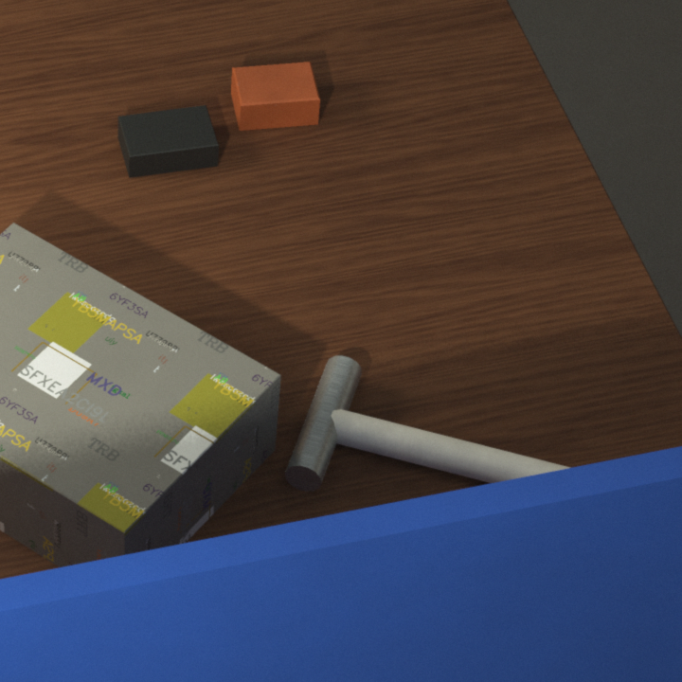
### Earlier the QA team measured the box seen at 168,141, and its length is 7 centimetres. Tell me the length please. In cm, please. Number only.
7

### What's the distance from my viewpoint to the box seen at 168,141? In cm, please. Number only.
218

